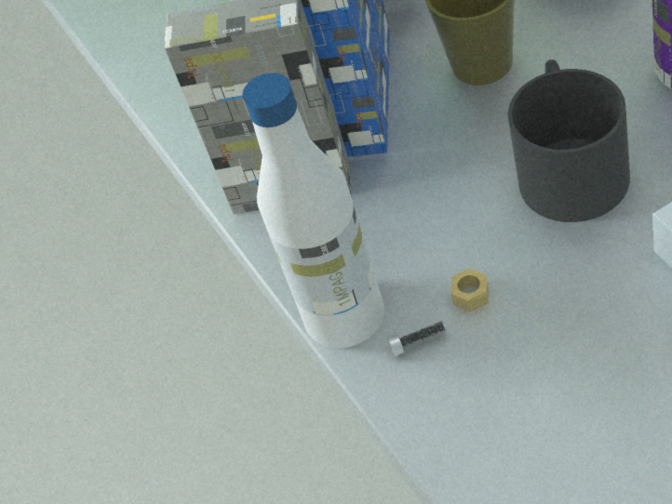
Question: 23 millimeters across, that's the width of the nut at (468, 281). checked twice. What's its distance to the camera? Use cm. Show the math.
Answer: Actual span: about 2.3 cm (your figure)
Endpoints: (450, 289), (488, 289)
Span in pixels = 488 - 450 = 38 px
Focal length: about 1310 px
Depth = focal length * actual span / span in pixels = 1310 * 2.3 / 38 = 79.3 cm
